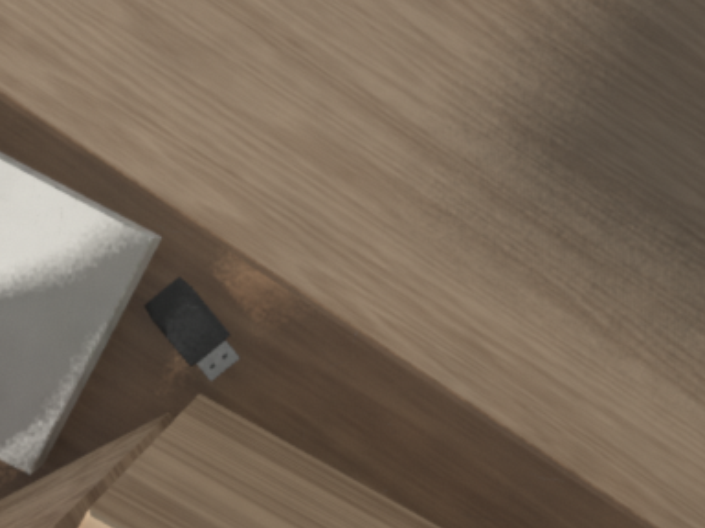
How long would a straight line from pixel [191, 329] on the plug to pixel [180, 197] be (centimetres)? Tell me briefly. Looks like 81.7 cm.
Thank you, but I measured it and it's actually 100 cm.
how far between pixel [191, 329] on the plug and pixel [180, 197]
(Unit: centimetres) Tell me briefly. Straight line: 100 cm.
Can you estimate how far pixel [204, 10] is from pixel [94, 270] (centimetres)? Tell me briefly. 104.9 cm
